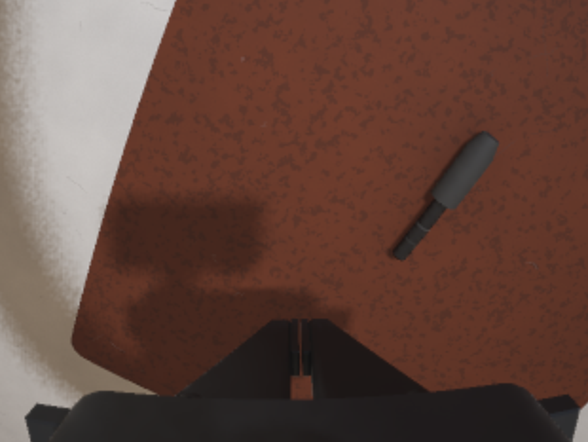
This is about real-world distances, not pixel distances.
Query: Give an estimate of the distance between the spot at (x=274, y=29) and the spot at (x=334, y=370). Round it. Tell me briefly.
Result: Close to 0.12 m.
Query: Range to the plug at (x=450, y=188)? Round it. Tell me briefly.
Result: Somewhere near 0.19 m.
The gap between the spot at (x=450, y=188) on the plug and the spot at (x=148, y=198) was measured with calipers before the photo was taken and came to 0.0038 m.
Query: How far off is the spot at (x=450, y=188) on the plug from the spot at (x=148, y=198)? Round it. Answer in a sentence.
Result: I think there's been a mix-up: it looks like 0.12 m, not 0.0038 m.
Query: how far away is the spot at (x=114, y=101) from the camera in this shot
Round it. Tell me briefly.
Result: Looks like 0.2 m.
